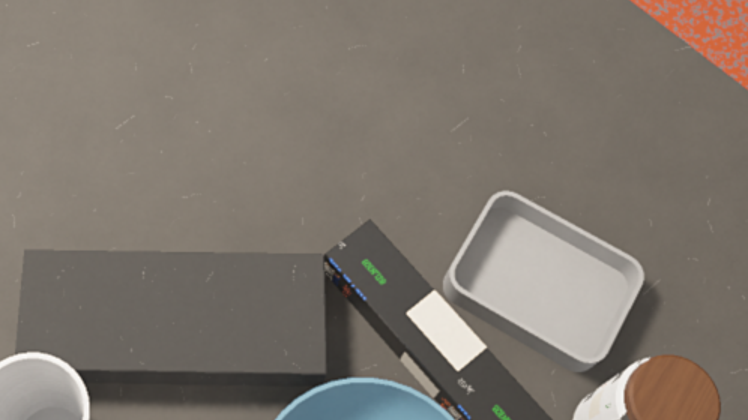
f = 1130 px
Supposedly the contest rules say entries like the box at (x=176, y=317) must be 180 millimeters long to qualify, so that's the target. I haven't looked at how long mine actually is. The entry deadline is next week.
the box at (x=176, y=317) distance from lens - 818 millimeters.
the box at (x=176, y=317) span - 223 millimeters.
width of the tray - 130 millimeters.
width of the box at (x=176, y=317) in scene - 96 millimeters.
